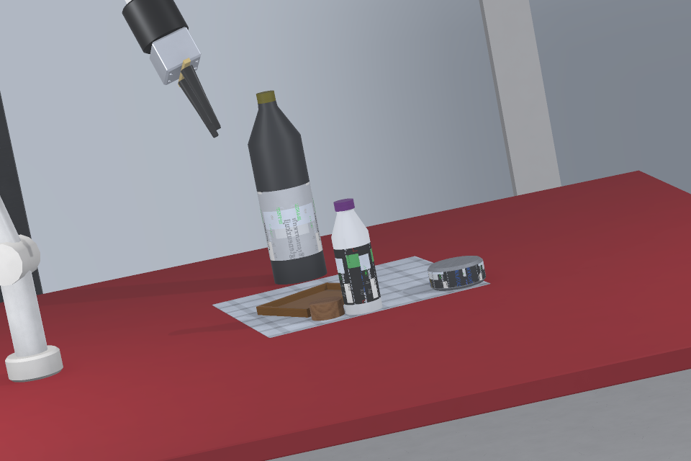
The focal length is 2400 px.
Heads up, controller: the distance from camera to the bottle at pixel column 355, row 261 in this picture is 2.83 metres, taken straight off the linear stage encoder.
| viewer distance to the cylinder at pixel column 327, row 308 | 2.84 metres |
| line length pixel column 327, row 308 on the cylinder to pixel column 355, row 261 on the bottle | 0.07 metres |
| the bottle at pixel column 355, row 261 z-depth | 2.83 metres |
